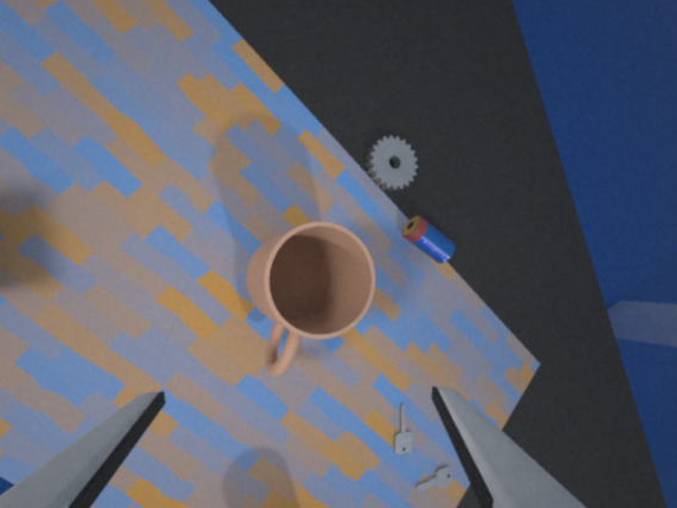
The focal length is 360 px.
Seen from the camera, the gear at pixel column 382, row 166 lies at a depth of 35.7 centimeters.
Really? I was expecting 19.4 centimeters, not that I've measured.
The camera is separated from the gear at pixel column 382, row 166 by 35.7 centimeters.
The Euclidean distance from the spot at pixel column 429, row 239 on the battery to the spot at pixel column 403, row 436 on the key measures 19.9 centimeters.
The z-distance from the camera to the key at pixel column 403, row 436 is 36.1 centimeters.
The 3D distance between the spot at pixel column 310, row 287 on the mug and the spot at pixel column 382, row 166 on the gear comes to 13.7 centimeters.
